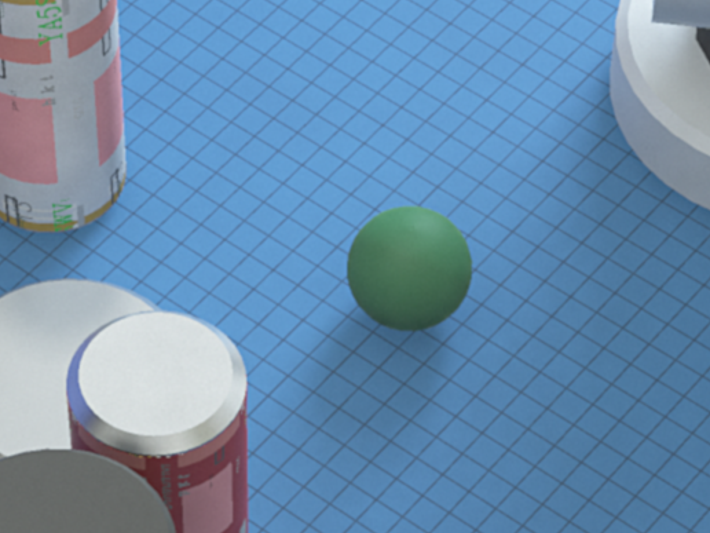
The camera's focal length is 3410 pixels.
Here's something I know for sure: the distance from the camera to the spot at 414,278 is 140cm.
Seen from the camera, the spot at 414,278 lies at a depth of 140cm.
